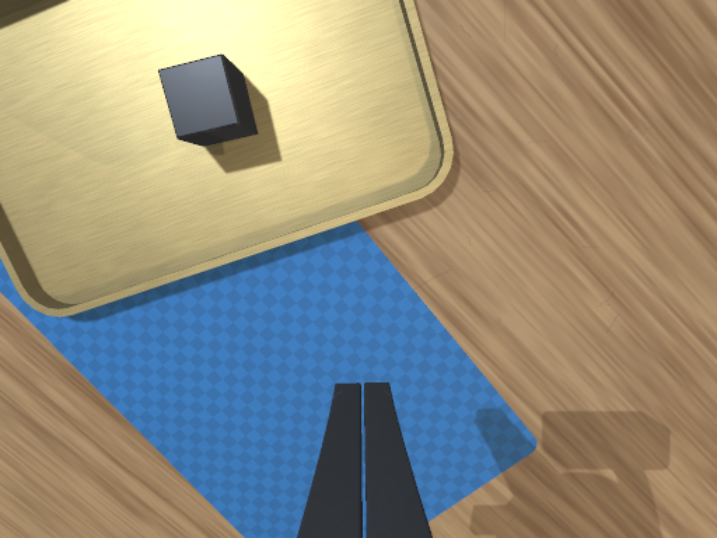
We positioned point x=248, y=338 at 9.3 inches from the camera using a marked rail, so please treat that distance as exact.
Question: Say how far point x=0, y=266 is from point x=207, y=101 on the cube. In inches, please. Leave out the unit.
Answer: 6.7

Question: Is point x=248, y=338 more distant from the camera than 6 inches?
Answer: Yes

